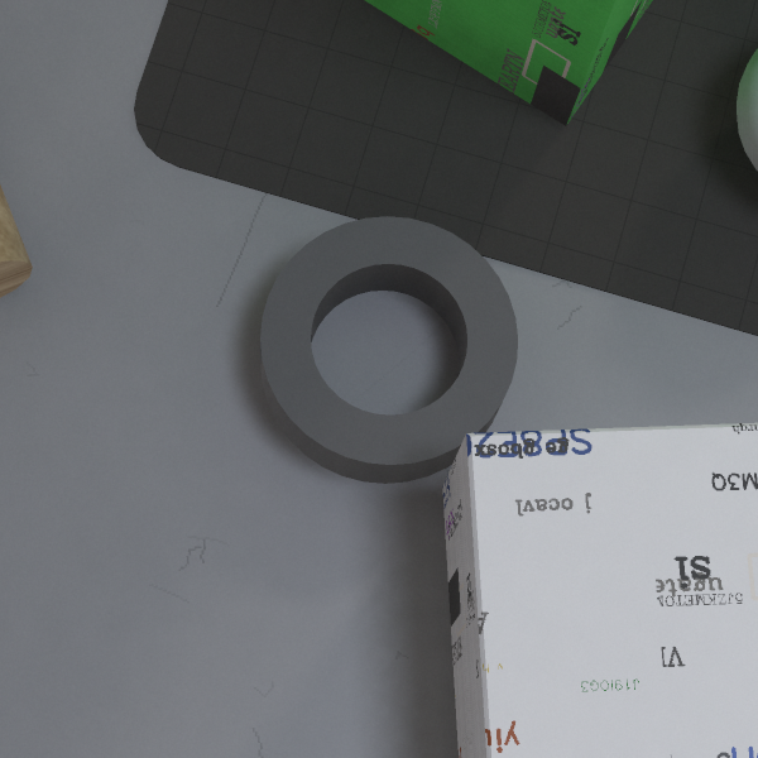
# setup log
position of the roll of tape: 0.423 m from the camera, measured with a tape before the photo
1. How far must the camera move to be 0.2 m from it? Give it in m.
0.223 m.
